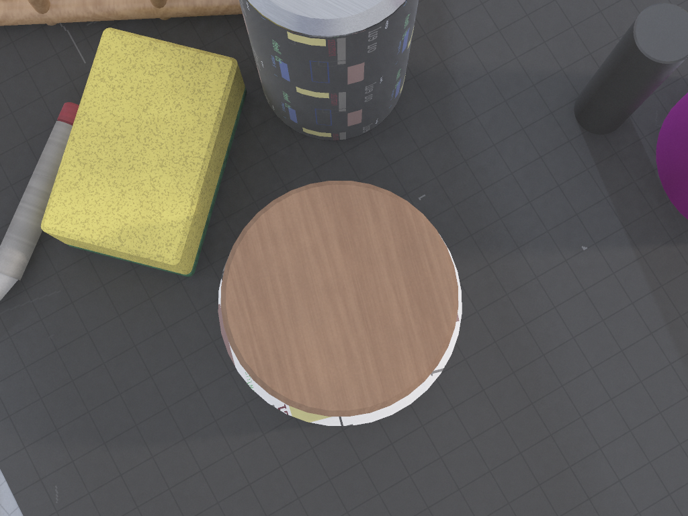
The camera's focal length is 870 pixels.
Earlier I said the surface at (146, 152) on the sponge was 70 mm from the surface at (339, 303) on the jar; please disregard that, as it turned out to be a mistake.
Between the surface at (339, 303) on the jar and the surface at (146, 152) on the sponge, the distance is 120 mm.
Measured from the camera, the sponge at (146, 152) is 360 mm away.
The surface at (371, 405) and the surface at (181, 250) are 114 mm apart.
